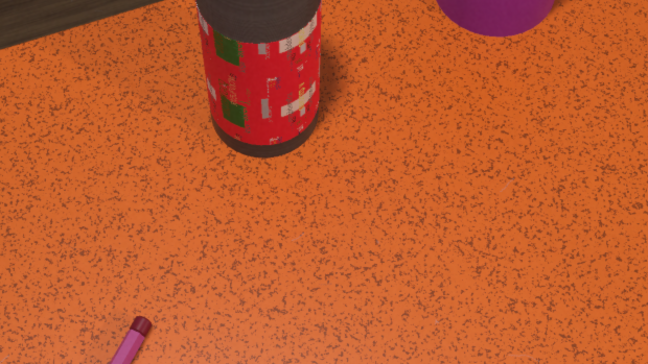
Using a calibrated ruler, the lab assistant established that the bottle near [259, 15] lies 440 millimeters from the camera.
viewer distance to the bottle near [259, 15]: 440 millimeters
